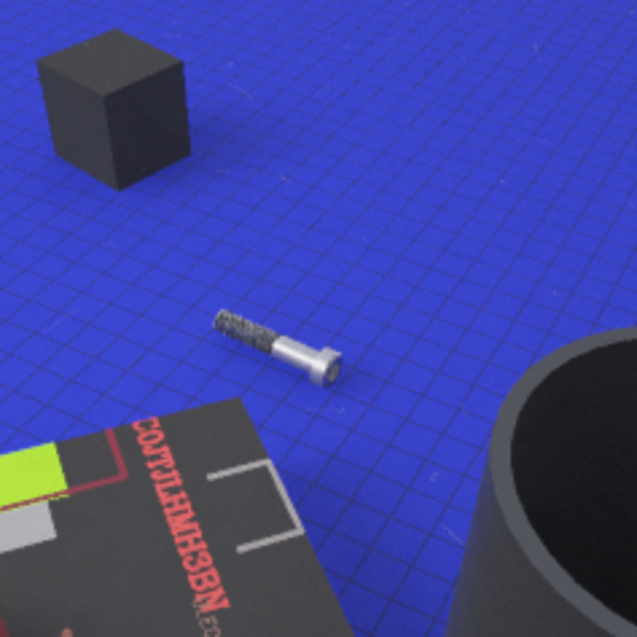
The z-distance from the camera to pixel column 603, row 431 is 0.17 meters.
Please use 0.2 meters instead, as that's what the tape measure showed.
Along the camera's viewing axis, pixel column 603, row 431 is 0.2 meters out.
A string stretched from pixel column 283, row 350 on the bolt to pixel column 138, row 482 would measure 0.103 meters.
